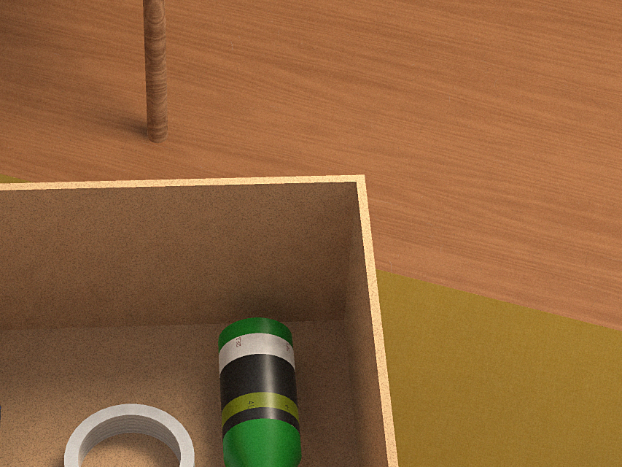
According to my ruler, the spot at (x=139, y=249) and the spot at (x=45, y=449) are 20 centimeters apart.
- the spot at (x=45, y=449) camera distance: 176 centimeters.
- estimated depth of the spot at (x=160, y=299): 182 centimeters.
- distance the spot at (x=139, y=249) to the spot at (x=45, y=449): 20 centimeters.
